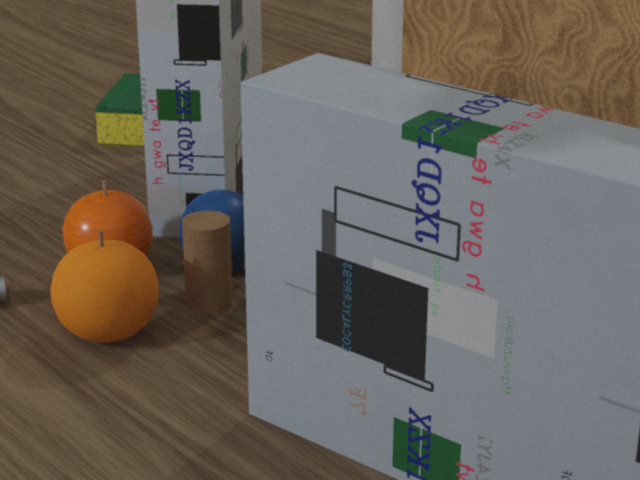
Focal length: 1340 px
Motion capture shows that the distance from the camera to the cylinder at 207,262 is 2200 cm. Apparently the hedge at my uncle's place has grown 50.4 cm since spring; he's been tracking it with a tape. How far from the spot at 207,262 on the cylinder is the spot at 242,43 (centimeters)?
approximately 22.3 cm

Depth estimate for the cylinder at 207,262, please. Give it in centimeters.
That 2200 cm doesn't fit this picture. I'd estimate 84.4 cm.

